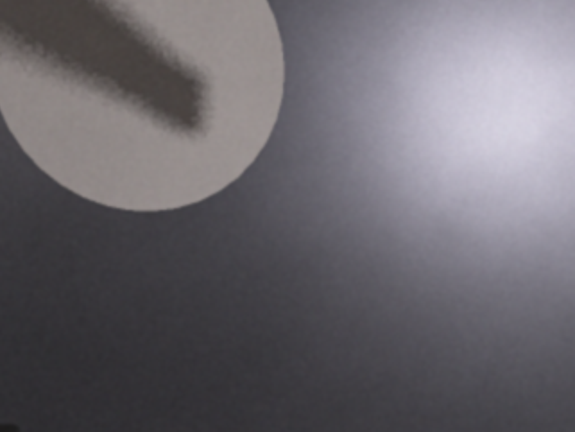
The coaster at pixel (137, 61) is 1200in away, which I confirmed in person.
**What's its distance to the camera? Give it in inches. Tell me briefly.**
About 8.1in, going by the photo. Is 1200in a typo?

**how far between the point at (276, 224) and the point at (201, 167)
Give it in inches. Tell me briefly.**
Close to 1.4in.

